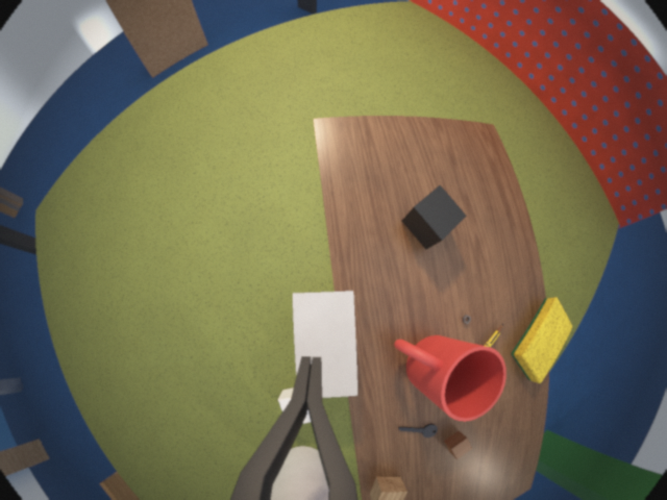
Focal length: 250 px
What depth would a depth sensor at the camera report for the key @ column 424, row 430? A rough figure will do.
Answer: 9 inches
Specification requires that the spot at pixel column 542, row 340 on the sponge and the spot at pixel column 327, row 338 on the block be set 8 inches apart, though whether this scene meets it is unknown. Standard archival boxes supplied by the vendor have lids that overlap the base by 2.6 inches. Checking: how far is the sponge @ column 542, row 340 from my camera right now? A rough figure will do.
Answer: 9 inches
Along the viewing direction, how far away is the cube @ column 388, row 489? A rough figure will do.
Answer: 7 inches
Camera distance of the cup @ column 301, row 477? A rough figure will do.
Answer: 6 inches
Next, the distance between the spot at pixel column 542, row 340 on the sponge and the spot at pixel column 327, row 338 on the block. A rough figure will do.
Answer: 11 inches
